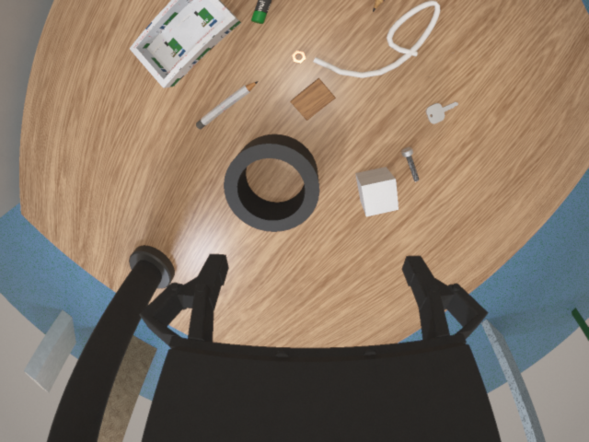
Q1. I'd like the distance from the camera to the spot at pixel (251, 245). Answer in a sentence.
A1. The scene depth at the spot at pixel (251, 245) is 382 millimetres.

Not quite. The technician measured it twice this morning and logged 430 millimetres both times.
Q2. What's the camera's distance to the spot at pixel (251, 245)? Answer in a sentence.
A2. Measured from the camera, the spot at pixel (251, 245) is 430 millimetres away.

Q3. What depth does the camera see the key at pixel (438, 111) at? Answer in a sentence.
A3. The camera is separated from the key at pixel (438, 111) by 294 millimetres.

